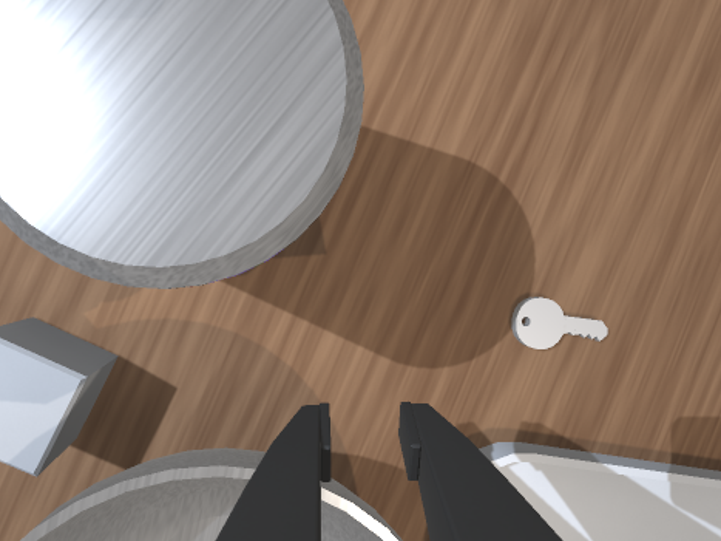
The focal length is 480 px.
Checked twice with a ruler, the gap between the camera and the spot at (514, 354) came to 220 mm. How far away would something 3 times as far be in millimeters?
660 mm.
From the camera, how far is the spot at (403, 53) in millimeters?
206 mm.
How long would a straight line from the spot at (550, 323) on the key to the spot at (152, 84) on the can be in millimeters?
189 mm.
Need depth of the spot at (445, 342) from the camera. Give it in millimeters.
214 mm.
